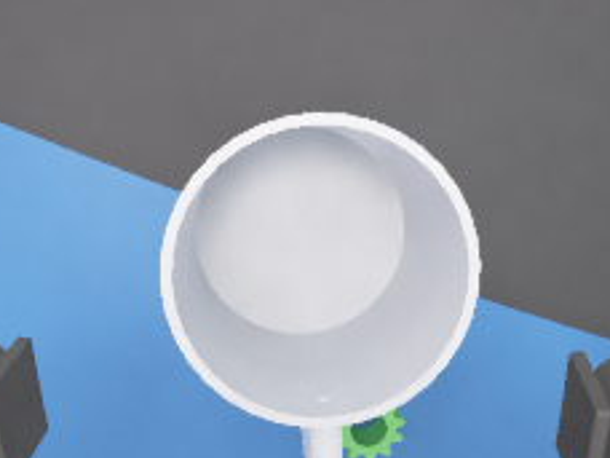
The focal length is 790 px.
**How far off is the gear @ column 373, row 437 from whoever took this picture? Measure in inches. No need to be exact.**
Approx. 12 inches.

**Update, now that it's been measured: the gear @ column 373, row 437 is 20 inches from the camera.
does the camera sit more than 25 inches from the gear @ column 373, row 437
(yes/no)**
No.

